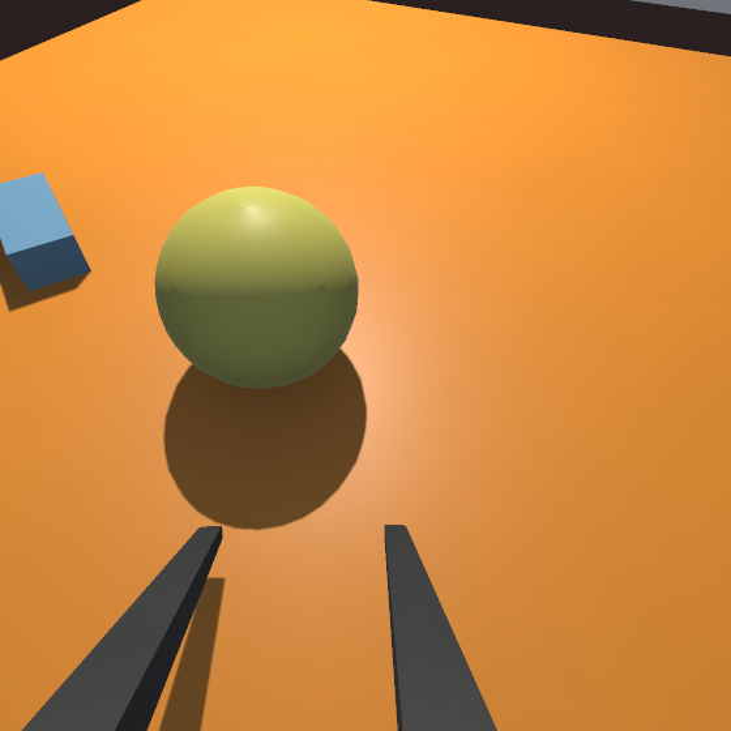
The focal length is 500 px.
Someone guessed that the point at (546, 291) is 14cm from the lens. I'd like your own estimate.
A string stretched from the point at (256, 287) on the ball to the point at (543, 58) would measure 39cm.
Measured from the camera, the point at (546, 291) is 23cm away.
